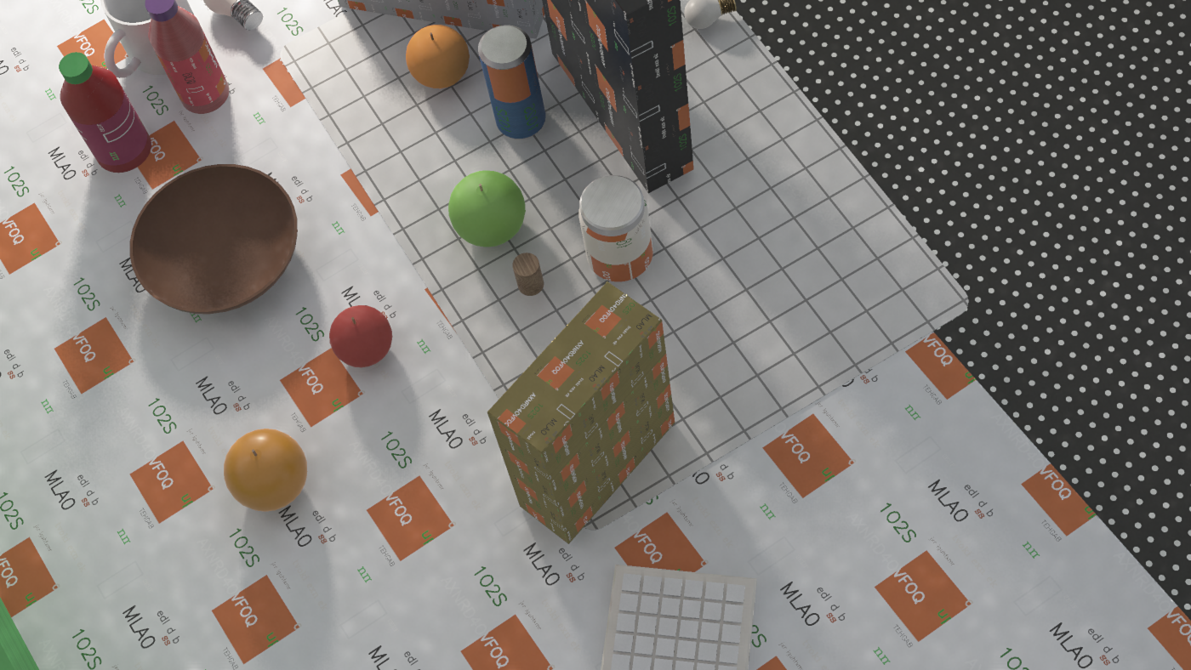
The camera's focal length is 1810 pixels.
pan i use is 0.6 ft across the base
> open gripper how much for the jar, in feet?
0.2 ft
